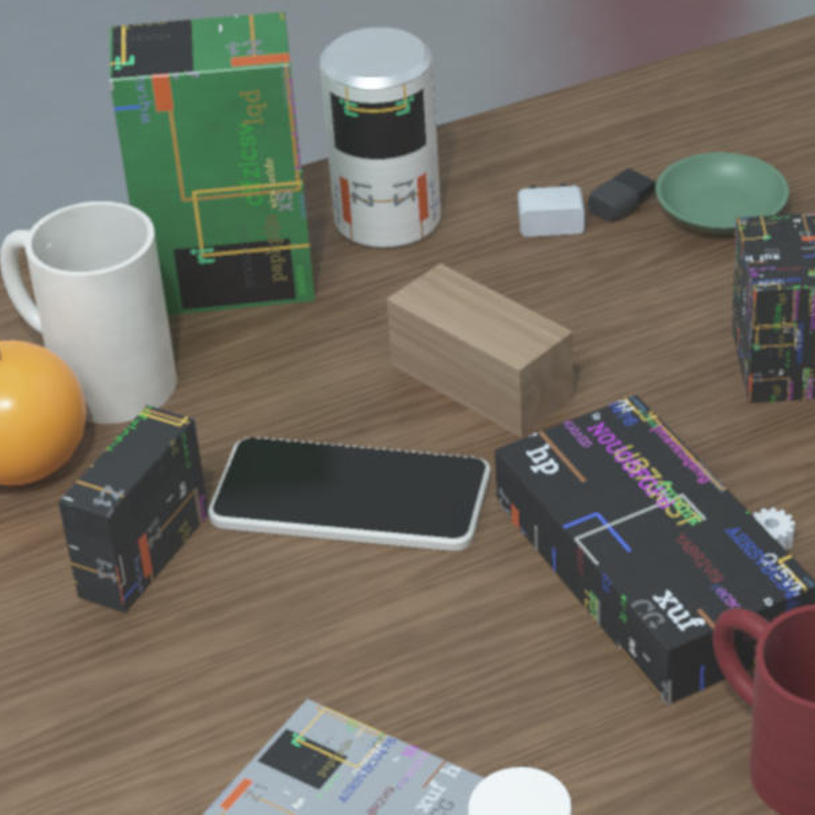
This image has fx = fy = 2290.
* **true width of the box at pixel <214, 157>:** 3.9 inches
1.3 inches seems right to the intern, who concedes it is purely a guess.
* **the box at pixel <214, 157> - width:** 3.9 inches
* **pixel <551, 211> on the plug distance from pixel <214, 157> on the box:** 8.7 inches
